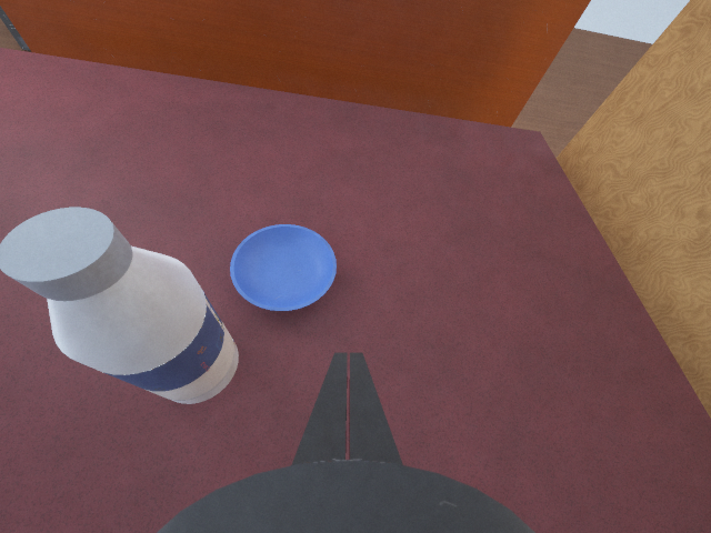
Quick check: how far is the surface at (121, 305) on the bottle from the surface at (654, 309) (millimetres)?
537
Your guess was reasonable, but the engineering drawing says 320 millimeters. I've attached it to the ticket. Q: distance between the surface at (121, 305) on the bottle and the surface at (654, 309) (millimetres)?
320
